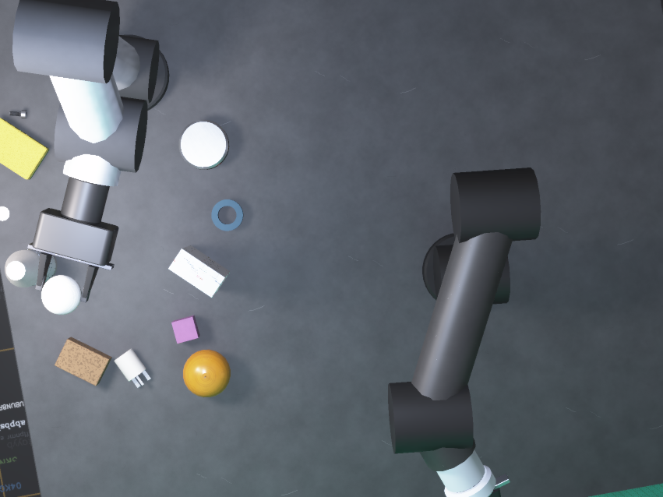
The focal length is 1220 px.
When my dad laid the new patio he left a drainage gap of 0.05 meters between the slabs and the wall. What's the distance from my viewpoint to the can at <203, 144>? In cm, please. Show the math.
Actual size ≈ 8.5 cm
Edges: (181, 133), (226, 155)
Apparent size = √((226 - 181)² + (155 - 133)²) = 50 px
Distance from the camera = focal length · actual size / apparent size = 1220 · 8.5 / 50 = 207.4 cm
